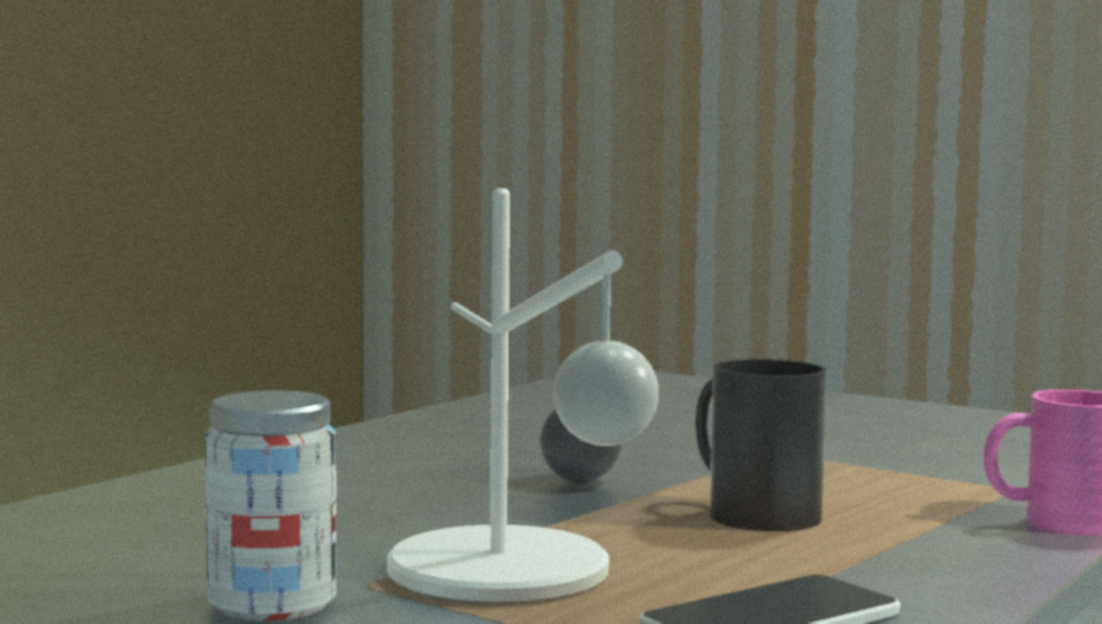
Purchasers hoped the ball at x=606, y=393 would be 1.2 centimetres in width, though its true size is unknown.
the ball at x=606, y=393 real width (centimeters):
5.5
